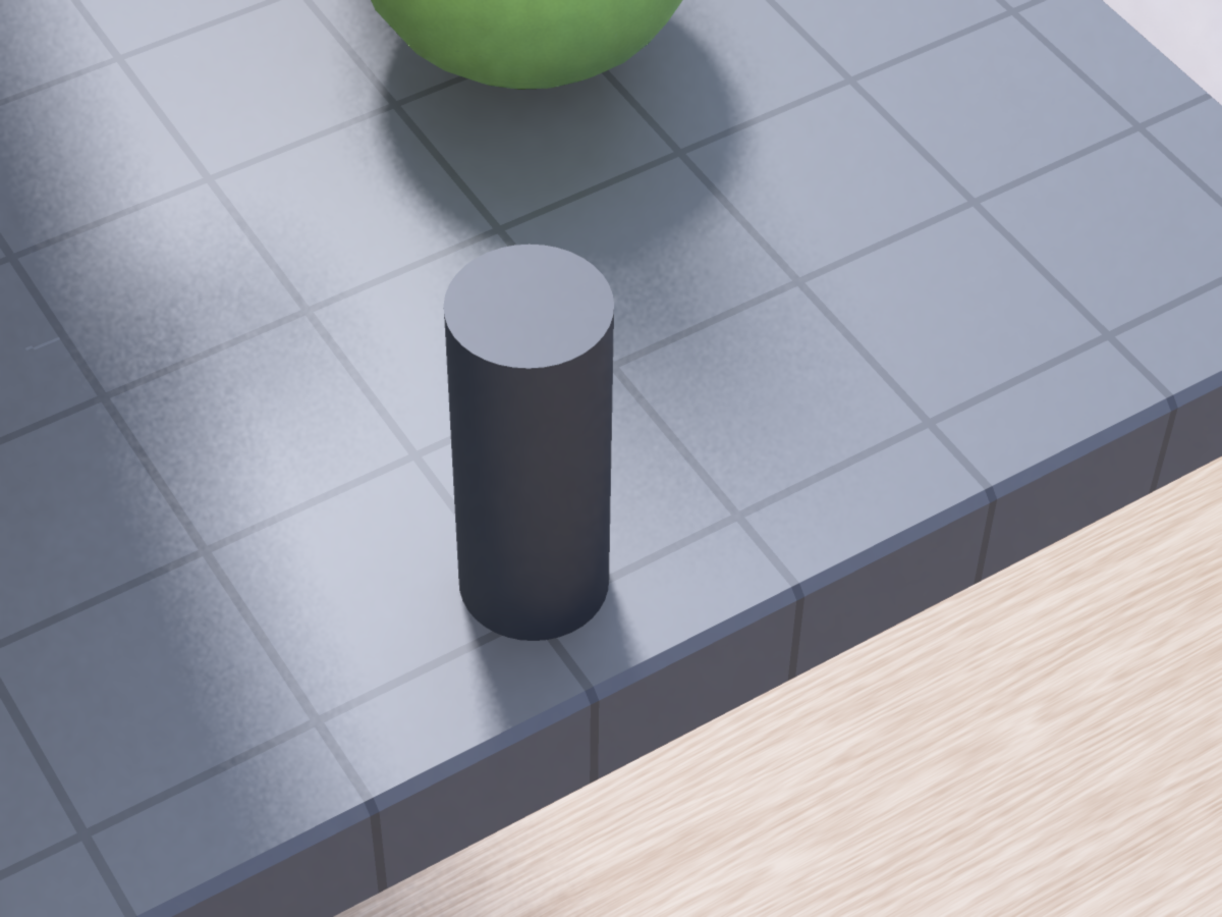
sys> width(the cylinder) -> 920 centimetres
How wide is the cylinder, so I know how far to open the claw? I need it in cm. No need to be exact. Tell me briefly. I think there's been a mix-up: it looks like 3 centimetres, not 920 centimetres.
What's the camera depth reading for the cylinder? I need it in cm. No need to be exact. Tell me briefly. Around 43 centimetres.
